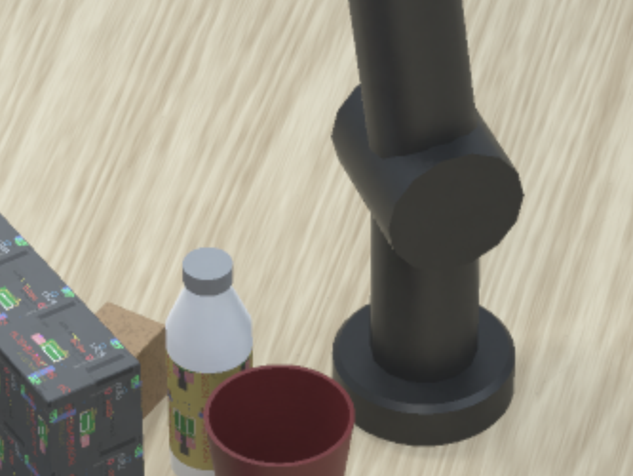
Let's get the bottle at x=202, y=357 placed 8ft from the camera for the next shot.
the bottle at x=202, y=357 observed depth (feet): 9
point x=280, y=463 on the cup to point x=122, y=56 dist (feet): 2
